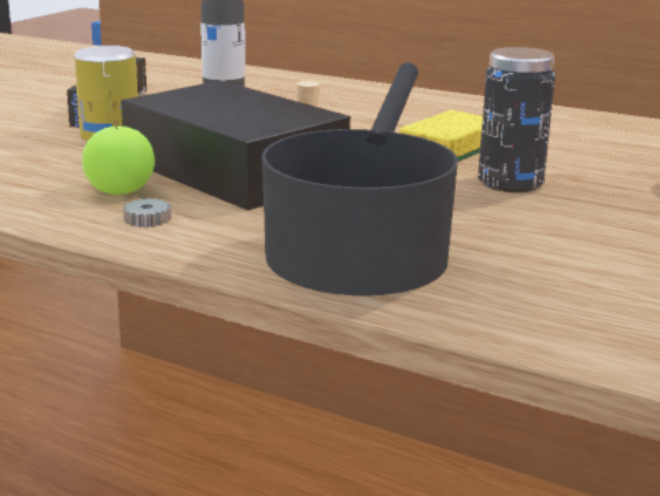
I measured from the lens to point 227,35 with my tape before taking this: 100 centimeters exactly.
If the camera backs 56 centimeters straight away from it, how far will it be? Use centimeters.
It works out to 156 centimeters.
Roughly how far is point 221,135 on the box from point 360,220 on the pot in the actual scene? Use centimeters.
I get 19.5 centimeters.
